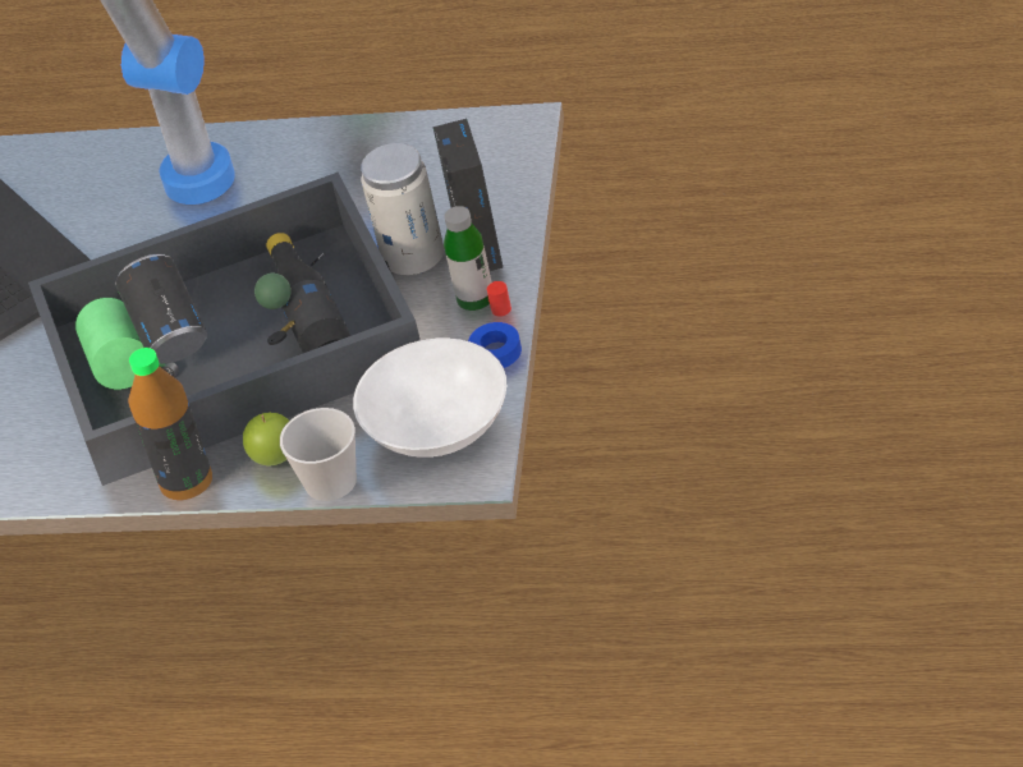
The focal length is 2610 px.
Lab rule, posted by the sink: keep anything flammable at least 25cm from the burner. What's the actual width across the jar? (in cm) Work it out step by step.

Distance ≈ 310.9 cm
Edges: (371, 216), (432, 201)
Size in the image = √((432 - 371)² + (216 - 201)²) = 63 px
Actual size = distance × size in the image / focal length = 310.9 × 63 / 2610 = 7.5 cm
